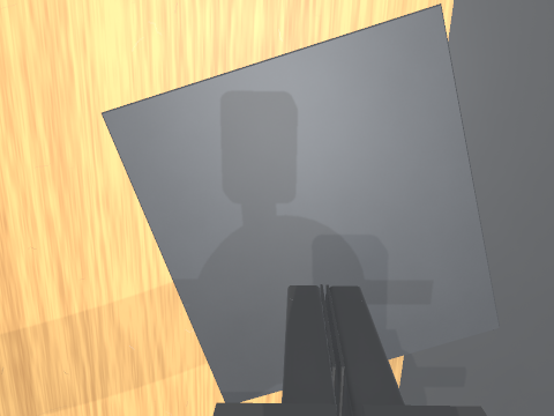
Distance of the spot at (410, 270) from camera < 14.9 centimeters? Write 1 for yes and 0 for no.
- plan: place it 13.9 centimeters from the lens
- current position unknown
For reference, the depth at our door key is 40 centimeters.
0.
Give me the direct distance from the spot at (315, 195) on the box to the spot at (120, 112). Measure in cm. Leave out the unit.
9.4
